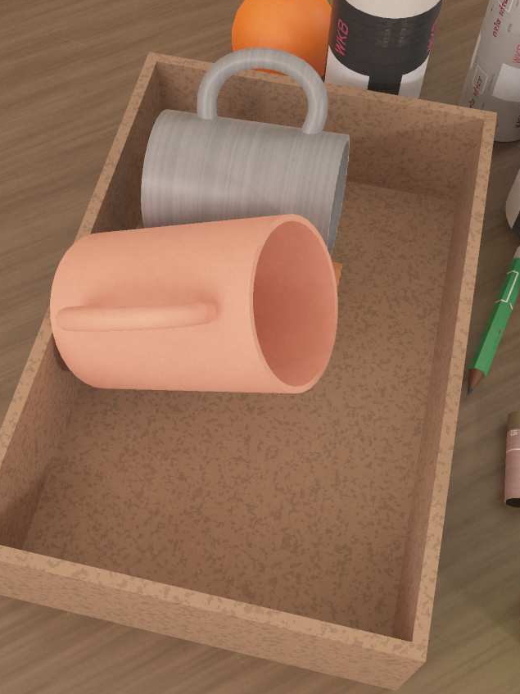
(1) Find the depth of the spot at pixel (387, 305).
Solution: 20.7 inches.
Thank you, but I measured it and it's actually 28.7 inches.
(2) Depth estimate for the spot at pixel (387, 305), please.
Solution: According to the information above, 28.7 inches.
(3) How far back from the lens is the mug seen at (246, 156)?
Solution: Depth: 23.9 inches.
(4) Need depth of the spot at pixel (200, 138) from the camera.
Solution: It's 24.2 inches away.
